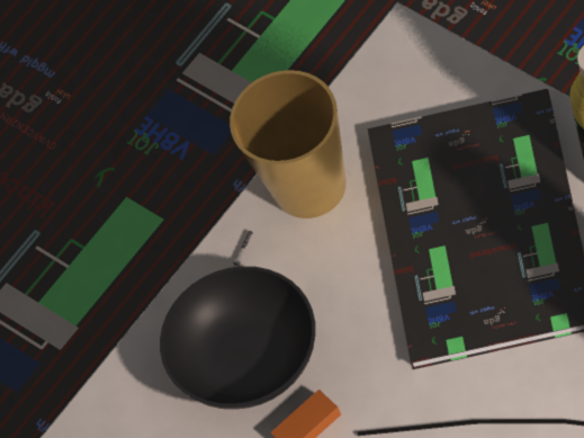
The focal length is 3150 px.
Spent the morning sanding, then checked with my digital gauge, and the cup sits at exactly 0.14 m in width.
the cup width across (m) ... 0.14
